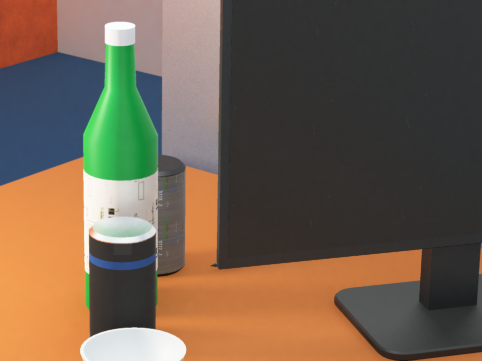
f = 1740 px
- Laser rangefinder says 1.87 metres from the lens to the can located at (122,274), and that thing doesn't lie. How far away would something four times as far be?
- Going by the figure you gave, it's 7.48 metres.
